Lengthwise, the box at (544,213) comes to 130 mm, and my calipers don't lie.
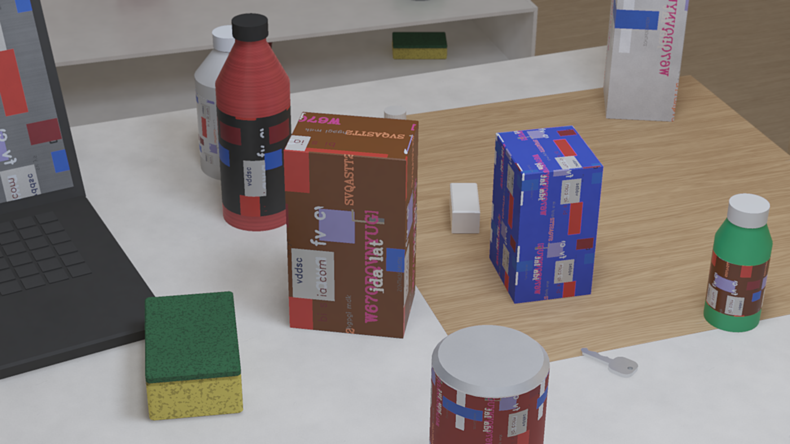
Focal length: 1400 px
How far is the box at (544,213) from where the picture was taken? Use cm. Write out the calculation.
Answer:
Real size = 13.0 cm (given)
Opposite edges: (541, 300), (550, 128)
Size in pixels = √((550 - 541)² + (300 - 128)²) = 172 px
Distance = focal length · real size / size in pixels = 1400 · 13.0 / 172 = 105.8 cm
